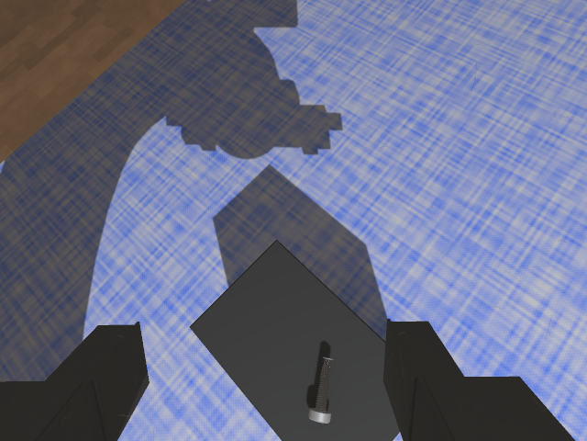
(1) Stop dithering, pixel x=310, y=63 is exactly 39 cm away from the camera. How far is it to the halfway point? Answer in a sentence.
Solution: That would be 19.5 cm.
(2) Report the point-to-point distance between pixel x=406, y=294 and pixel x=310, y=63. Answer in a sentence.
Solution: It comes to 27 cm.
